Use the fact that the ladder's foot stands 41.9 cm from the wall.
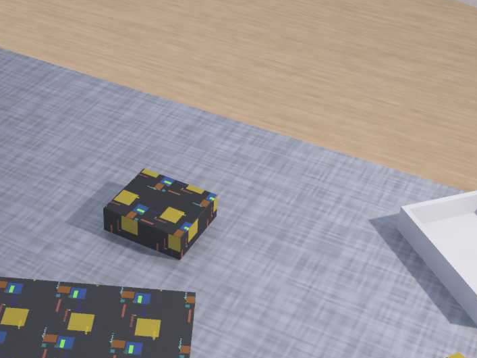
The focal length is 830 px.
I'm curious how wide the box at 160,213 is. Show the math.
Distance: about 79.2 cm
Opposite edges: (116, 194), (204, 229)
Apparent size = sqrt((204 - 116)^2 + (229 - 194)^2) = 95 px
Actual size = distance * apparent size / focal length = 79.2 * 95 / 830 = 9.1 cm
